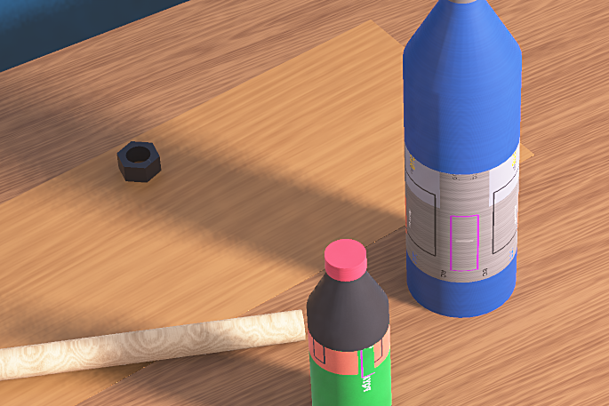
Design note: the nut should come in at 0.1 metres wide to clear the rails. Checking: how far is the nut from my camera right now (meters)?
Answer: 2.08 metres
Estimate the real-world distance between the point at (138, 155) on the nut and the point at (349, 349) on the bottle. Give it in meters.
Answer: 0.38 metres
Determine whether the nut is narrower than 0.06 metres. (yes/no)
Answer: yes
